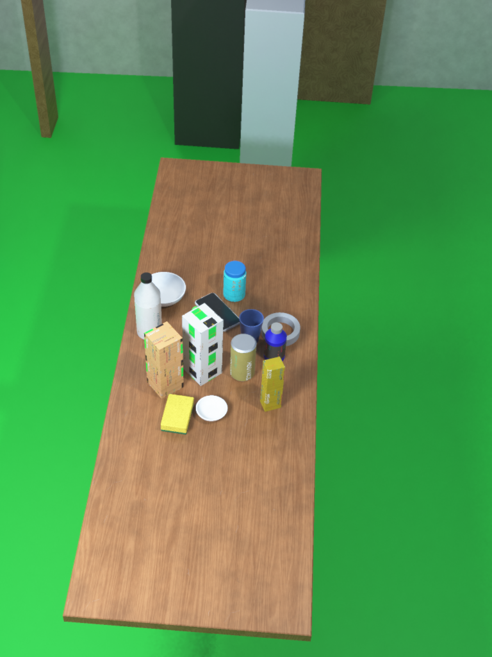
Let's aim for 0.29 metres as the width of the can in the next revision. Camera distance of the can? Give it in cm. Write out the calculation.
True size ≈ 6.3 cm
Edge pixels: (231, 357), (255, 357)
Size in pixels = 255 - 231 = 24 px
Focal length ≈ 940 px
Depth = focal length · true size / size in pixels = 940 · 6.3 / 24 = 246.8 cm
